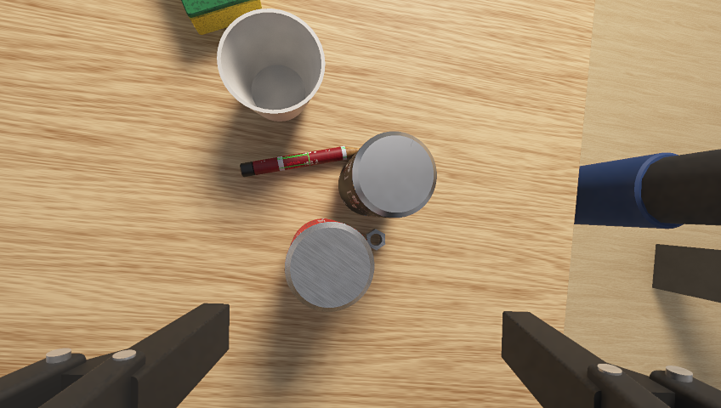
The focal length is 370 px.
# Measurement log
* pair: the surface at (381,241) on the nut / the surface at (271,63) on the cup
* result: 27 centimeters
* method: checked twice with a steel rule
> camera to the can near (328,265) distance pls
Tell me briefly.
33.4 centimeters from the camera.
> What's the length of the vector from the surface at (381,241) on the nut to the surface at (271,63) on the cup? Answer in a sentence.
It comes to 27 centimeters.
